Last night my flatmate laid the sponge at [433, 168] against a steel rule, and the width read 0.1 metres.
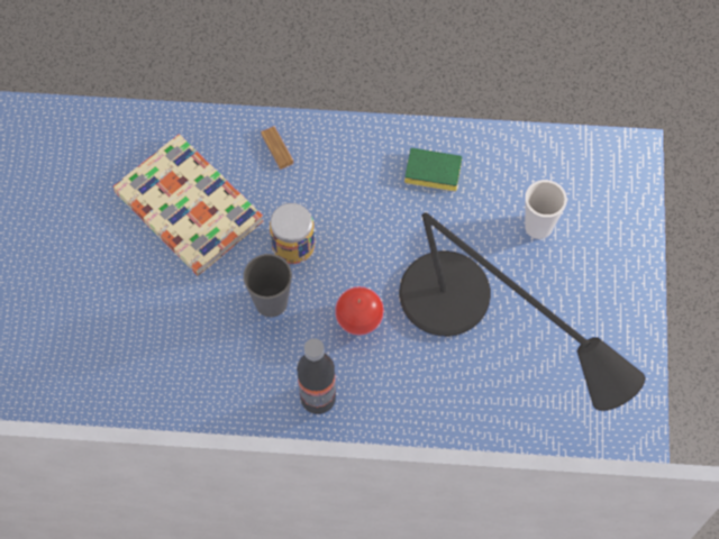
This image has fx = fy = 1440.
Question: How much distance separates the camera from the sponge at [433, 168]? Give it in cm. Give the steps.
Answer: True size ≈ 10.0 cm (your figure)
Endpoints: (406, 164), (458, 173)
Apparent size = √((458 − 406)² + (173 − 164)²) = 53 px
Depth = focal length × true size / apparent size = 1440 × 10.0 / 53 = 271.7 cm
